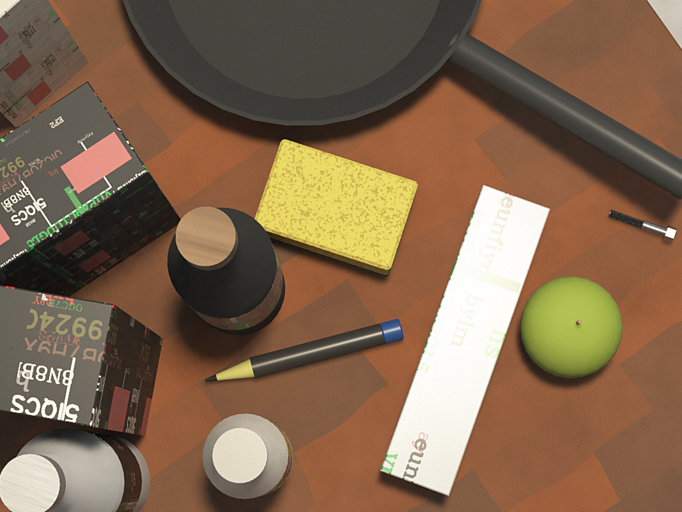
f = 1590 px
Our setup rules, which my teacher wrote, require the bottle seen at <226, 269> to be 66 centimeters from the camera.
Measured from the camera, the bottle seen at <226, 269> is 82 centimeters away.
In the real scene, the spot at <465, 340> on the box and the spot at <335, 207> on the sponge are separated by 11 centimeters, point to point.
